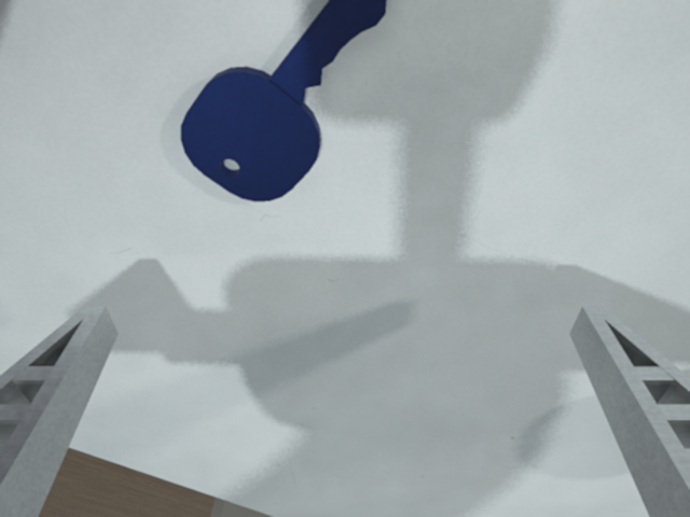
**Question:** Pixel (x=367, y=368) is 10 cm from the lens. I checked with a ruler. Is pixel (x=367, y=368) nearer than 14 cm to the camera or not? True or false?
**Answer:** true

